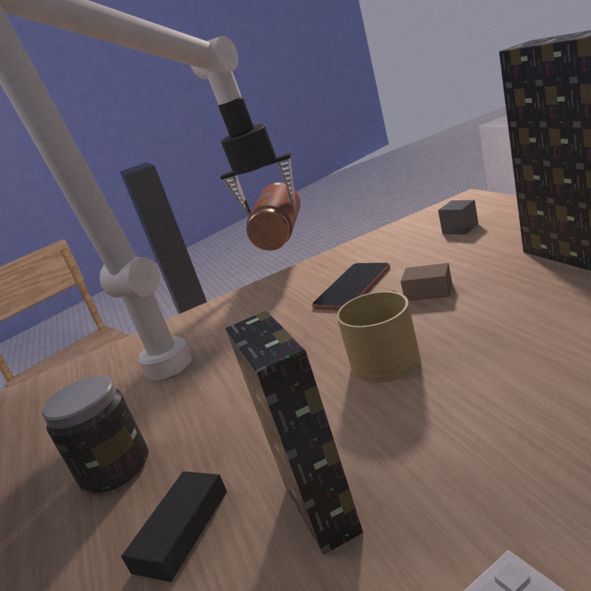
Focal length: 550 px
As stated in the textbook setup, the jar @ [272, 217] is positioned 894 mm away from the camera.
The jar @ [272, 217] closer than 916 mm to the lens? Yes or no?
Yes.
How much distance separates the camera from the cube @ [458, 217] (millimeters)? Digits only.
887
